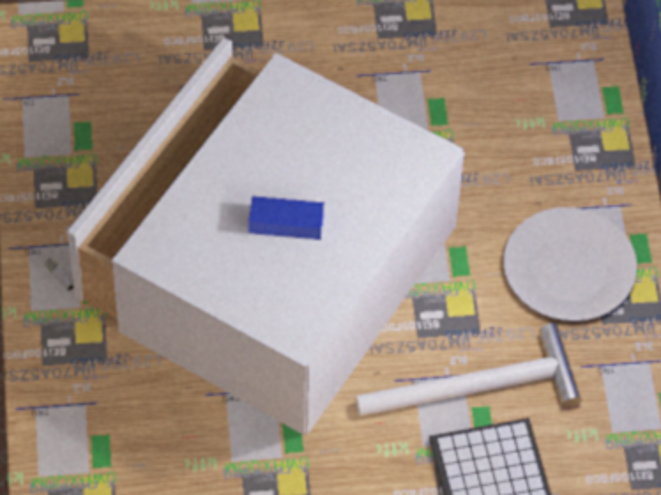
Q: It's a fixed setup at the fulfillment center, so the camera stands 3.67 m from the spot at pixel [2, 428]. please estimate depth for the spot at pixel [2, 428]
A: 3.67 m
